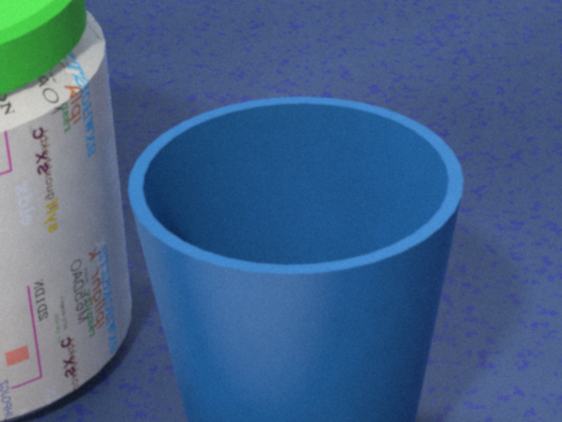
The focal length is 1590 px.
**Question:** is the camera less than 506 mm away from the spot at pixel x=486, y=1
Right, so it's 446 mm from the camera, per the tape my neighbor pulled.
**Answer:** Yes.

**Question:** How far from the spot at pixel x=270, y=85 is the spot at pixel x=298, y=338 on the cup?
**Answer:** About 173 mm.

